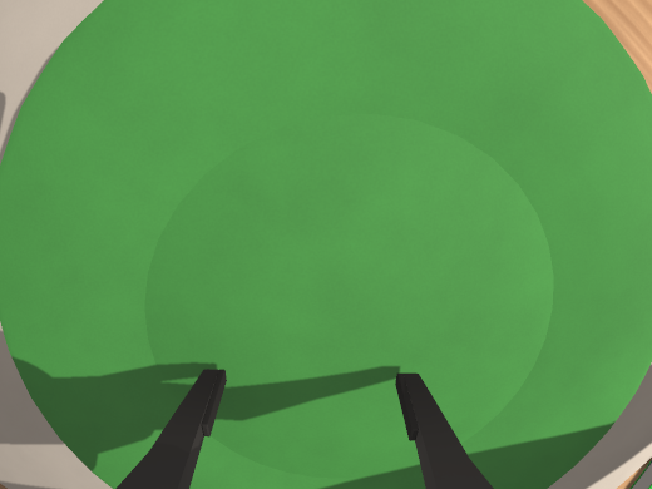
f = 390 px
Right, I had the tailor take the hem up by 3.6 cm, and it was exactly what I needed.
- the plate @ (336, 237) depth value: 12 cm
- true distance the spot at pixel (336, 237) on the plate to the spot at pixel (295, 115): 4 cm
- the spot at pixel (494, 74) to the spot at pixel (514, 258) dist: 6 cm
